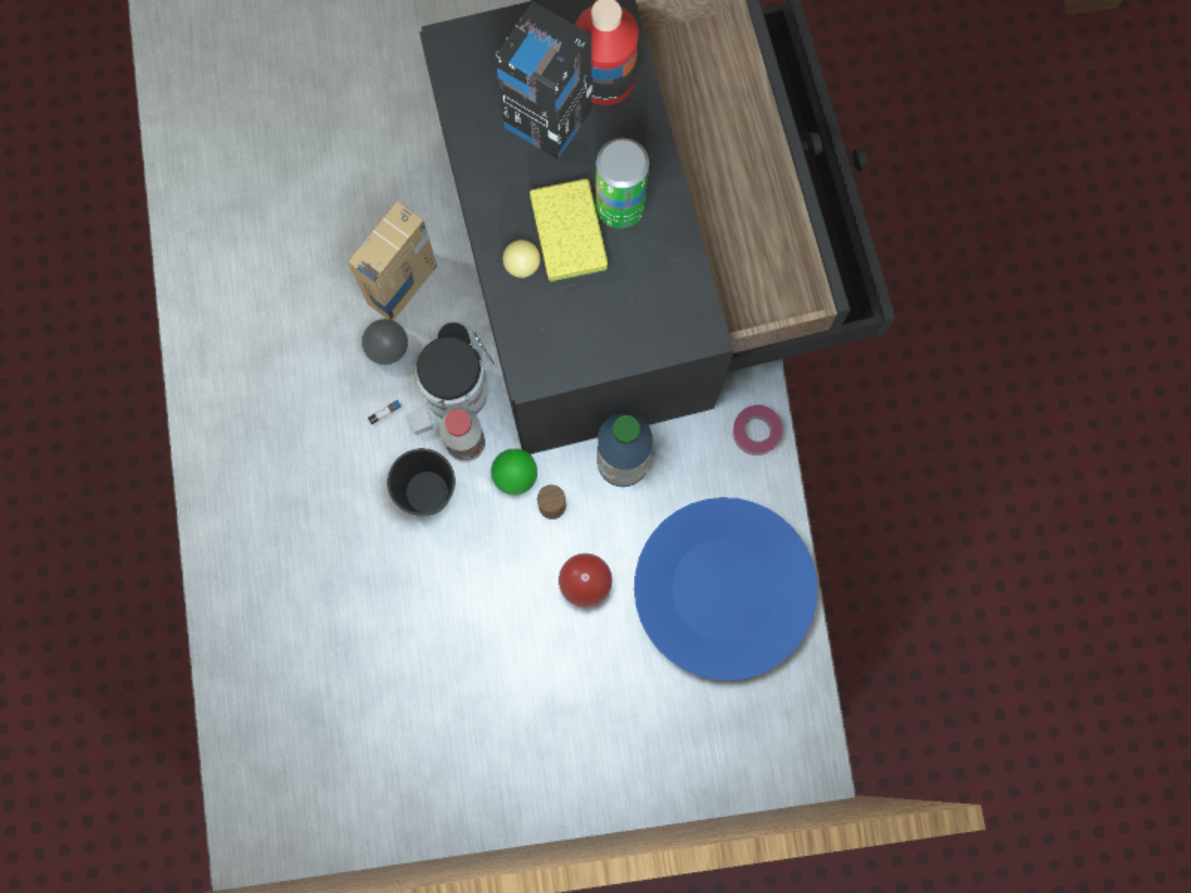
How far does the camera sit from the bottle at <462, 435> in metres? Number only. 1.92
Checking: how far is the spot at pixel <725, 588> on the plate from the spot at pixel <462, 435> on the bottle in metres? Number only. 0.37
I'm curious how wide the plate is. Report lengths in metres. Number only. 0.22
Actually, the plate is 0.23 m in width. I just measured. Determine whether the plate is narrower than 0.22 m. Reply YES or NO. NO
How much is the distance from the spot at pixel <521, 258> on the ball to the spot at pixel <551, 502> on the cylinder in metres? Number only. 0.37
